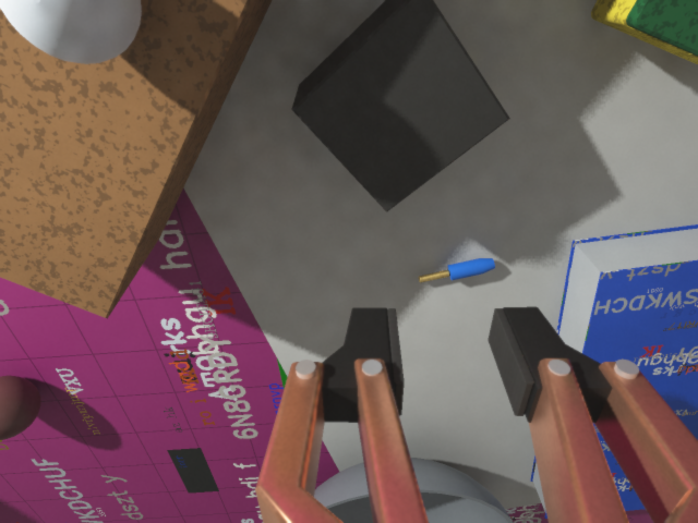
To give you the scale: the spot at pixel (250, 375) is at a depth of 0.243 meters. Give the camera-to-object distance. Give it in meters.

0.243

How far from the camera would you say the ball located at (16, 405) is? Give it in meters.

0.219

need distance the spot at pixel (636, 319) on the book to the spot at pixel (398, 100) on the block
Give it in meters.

0.148

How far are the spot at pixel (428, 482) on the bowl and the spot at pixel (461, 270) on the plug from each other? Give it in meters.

0.123

